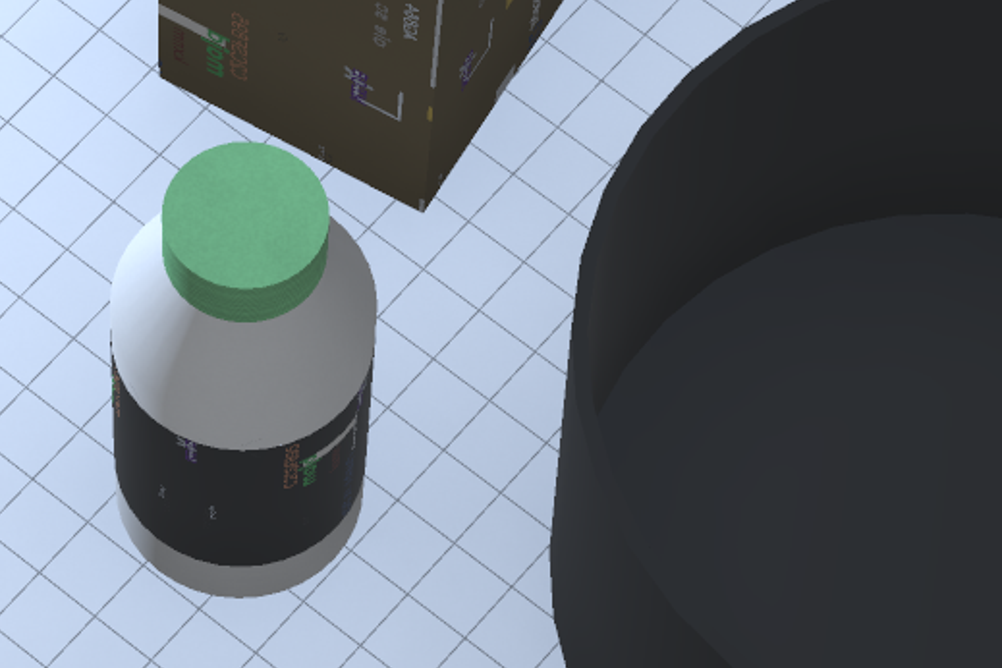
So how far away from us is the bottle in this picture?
866 mm

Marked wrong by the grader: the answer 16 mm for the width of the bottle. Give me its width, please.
48 mm

